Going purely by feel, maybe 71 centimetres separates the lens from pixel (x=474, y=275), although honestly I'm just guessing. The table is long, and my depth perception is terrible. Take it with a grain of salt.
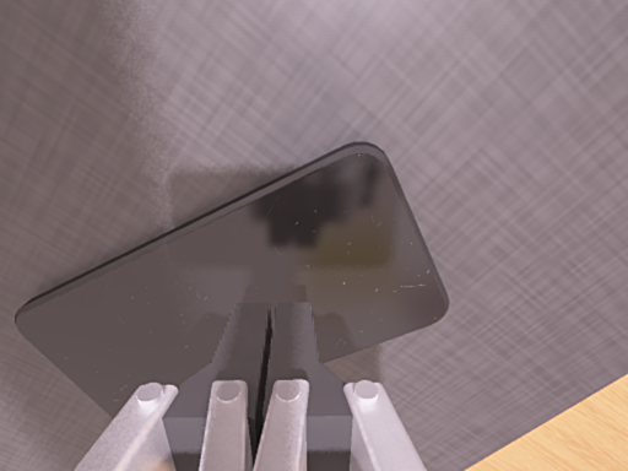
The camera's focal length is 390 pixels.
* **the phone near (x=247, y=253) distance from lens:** 13.3 centimetres
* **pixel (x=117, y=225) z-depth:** 13.8 centimetres
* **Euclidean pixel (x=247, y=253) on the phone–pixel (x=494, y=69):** 9.5 centimetres
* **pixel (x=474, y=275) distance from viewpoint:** 14.4 centimetres
